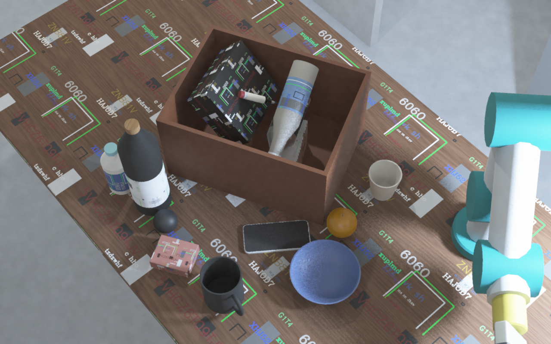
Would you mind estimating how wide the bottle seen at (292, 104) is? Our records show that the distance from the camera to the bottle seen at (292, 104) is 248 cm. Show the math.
Depth = 248.0 cm (your figure)
Edges: (278, 104), (303, 113)
Size in the image = √((303 - 278)² + (113 - 104)²) = 27 px
Focal length ≈ 810 px
Actual size = depth × size in the image / focal length = 248.0 × 27 / 810 = 8.3 cm
